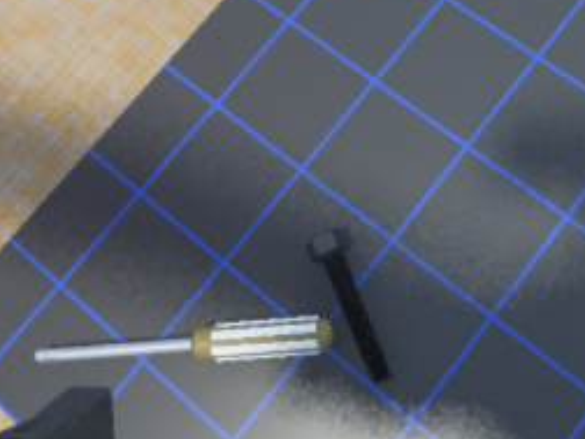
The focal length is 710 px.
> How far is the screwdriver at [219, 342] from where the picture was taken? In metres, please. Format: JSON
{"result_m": 0.299}
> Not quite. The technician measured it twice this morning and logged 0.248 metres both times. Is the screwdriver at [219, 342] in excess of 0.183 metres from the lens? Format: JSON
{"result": true}
